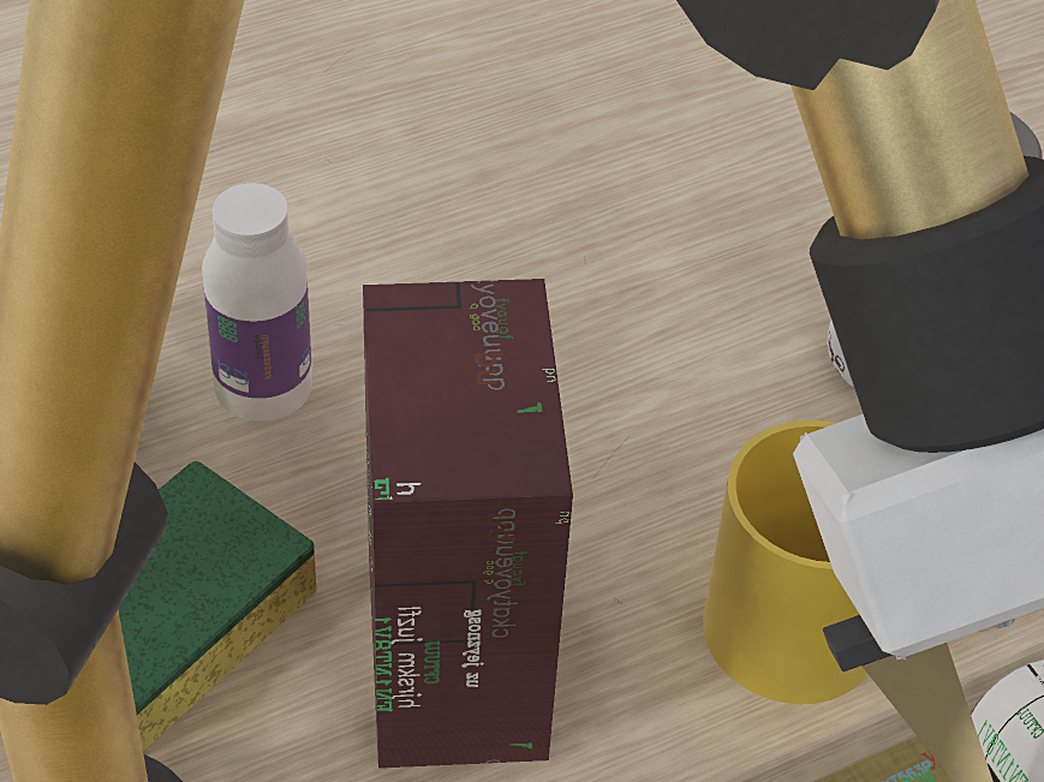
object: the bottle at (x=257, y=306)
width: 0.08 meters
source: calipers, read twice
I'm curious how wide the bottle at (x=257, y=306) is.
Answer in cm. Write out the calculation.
Physical size = 8.0 cm (from the question)
There's nothing to calculate: the width is 8.0 cm.
